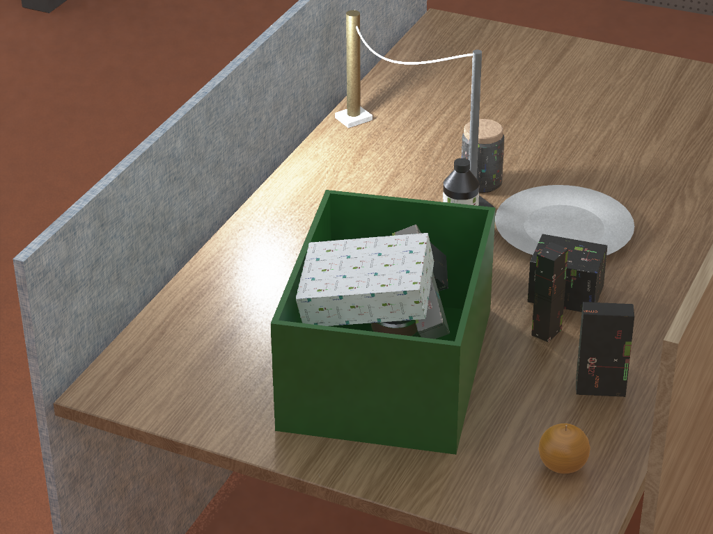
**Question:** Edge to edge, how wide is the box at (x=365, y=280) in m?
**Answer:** 0.22 meters

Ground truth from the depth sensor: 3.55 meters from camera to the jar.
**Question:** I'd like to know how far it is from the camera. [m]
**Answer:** 3.55 meters

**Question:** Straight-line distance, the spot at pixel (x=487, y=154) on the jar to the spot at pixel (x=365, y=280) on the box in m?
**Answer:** 0.74 meters

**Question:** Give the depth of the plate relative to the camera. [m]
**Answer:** 3.52 meters

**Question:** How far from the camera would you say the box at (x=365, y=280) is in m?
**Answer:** 2.91 meters

